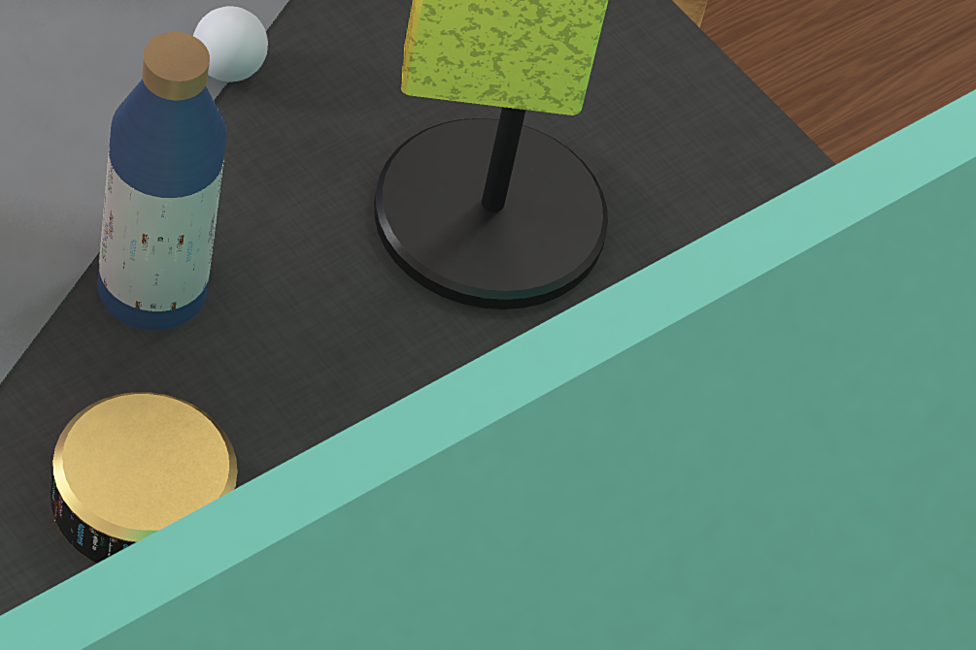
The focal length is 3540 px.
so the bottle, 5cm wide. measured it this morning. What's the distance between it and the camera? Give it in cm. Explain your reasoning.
Real size = 5.0 cm (given)
Endpoints: (107, 175), (219, 186)
Apparent size = √((219 - 107)² + (186 - 175)²) = 113 px
Depth = focal length · real size / apparent size = 3540 · 5.0 / 113 = 156.6 cm
